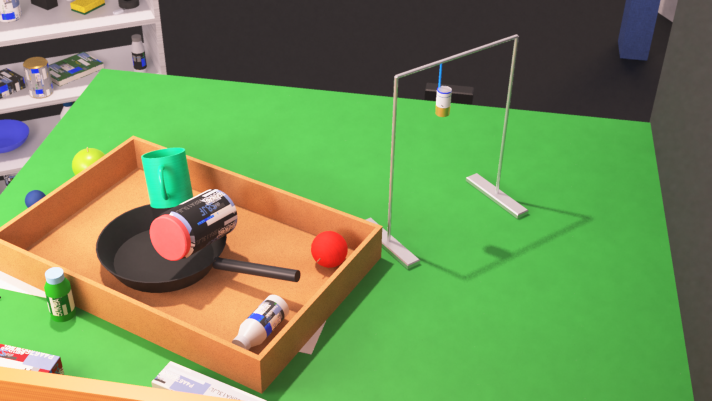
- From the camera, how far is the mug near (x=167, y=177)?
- 1.79 m, roughly.
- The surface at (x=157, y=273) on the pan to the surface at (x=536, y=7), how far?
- Roughly 3.32 m in a straight line.
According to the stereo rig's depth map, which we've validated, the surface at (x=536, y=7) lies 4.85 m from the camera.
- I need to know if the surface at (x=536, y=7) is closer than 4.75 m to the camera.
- No.
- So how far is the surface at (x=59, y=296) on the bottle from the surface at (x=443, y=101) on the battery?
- Straight line: 0.78 m.
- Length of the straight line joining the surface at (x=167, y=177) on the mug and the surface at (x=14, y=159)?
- 1.56 m
